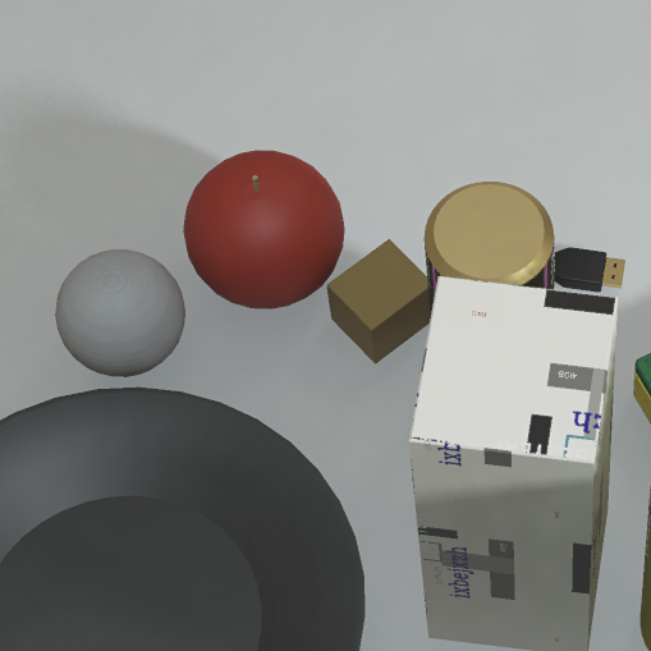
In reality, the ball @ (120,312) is 5.6 cm wide.
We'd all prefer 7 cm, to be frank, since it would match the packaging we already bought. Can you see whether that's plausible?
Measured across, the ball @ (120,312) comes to 5.6 cm.
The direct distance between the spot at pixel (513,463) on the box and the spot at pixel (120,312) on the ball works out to 25.3 cm.
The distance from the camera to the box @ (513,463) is 99.7 cm.
